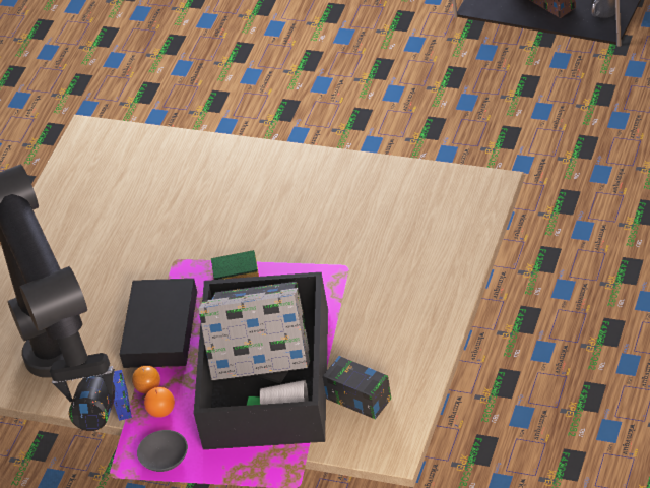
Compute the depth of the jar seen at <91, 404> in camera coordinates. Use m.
Around 4.34 m.
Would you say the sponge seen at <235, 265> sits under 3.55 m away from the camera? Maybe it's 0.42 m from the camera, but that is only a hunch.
No.
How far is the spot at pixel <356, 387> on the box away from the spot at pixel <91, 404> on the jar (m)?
Just about 0.6 m.
